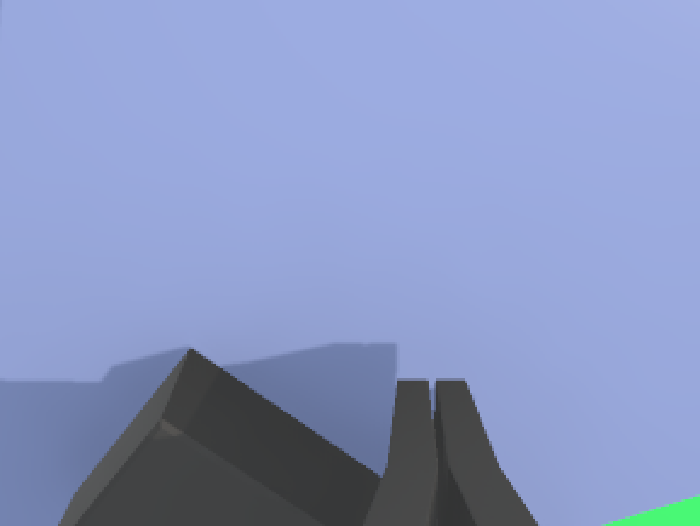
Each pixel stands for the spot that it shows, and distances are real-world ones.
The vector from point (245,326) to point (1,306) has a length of 4 centimetres.
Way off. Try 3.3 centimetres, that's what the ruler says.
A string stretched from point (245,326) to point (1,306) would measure 3.3 centimetres.
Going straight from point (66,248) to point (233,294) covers 2.3 centimetres.
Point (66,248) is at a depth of 12.4 centimetres.
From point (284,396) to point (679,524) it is 6 centimetres.
